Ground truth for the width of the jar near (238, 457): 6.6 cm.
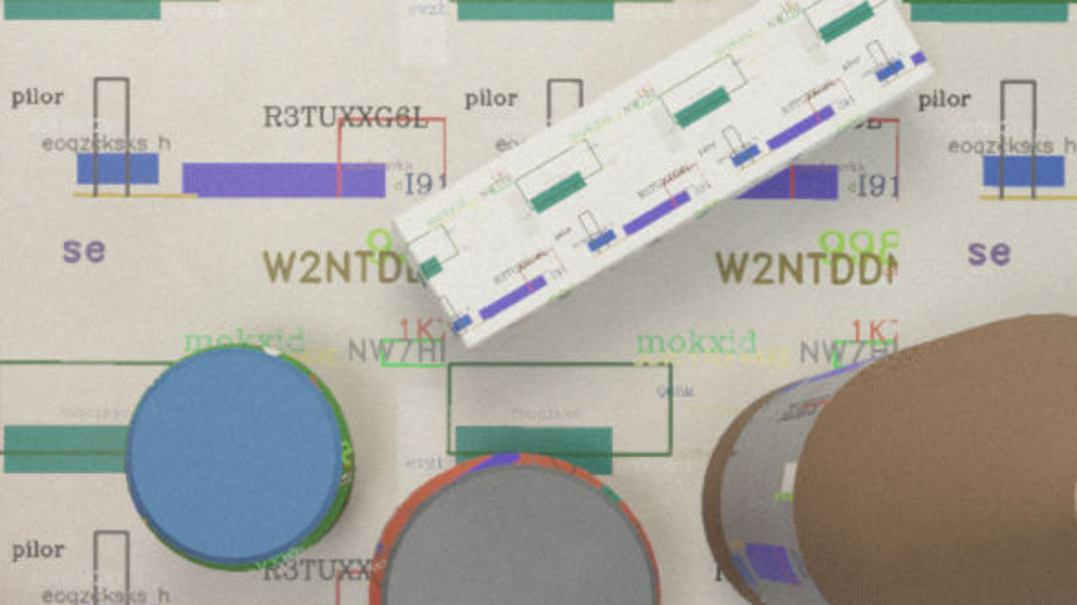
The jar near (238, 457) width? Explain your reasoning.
Real size ~ 6.6 cm (given)
No estimate is needed, so the answer is 6.6 cm.
